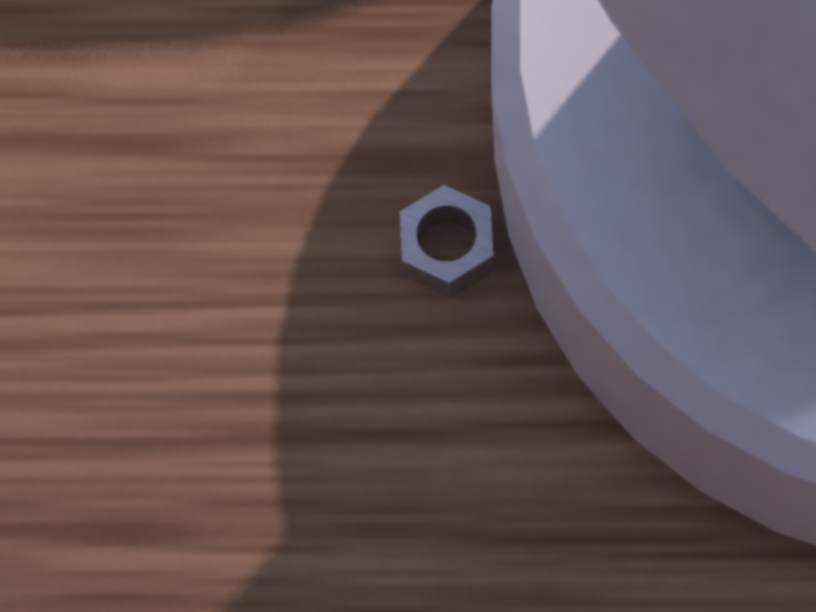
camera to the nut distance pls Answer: 47.1 centimetres
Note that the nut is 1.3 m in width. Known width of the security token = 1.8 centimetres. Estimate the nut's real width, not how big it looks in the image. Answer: Roughly 1.3 centimetres. The 1.3 m figure must have the wrong number or unit.
